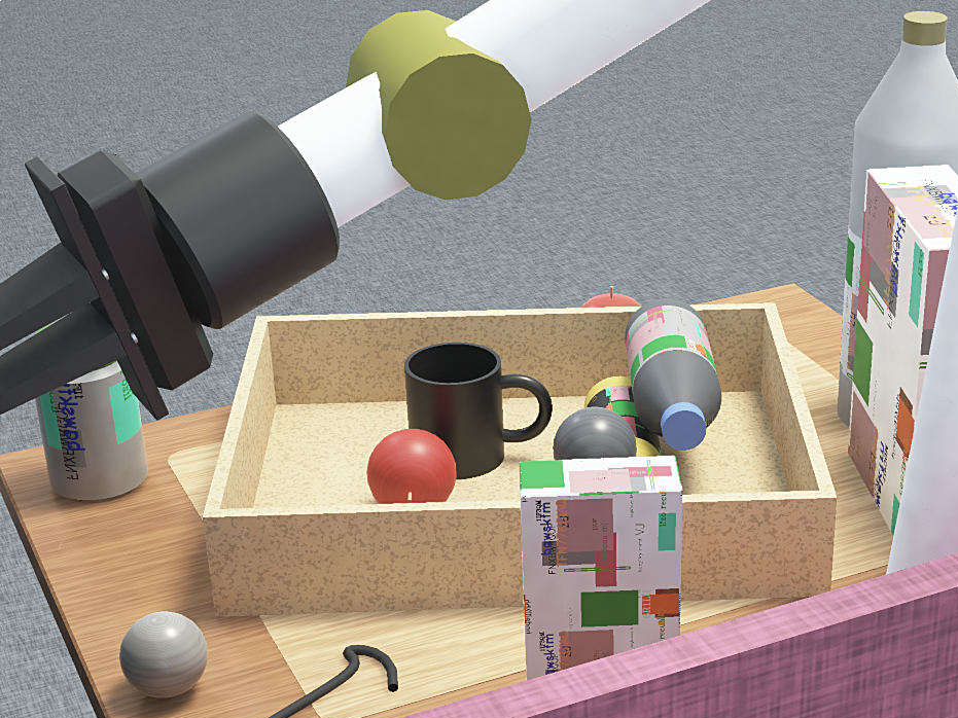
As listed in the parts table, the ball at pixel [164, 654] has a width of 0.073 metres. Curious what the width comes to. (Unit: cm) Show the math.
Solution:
Real size ~ 7.3 cm, as given
No estimate is needed, so the answer is 7.3 cm.
